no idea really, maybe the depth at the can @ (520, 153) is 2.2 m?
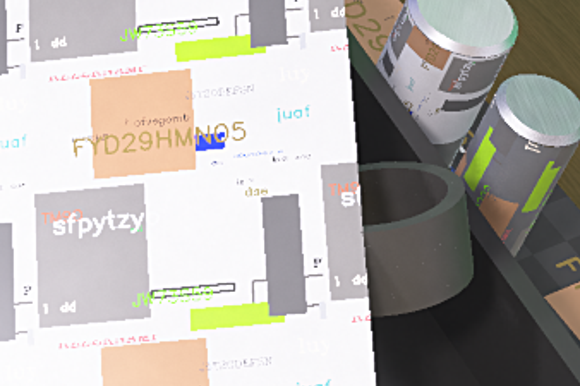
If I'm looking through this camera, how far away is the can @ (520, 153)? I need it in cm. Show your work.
Physical size ≈ 5.2 cm
Edge pixels: (474, 134), (556, 180)
Size in pixels = √((556 - 474)² + (180 - 134)²) = 94 px
Focal length ≈ 2570 px
Distance = focal length × physical size / size in pixels = 2570 × 5.2 / 94 = 142.2 cm
